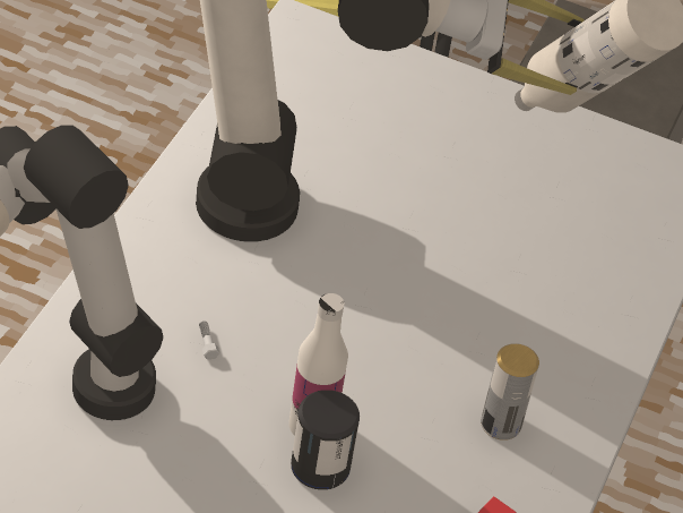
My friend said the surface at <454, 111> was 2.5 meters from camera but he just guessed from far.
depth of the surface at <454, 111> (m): 2.91
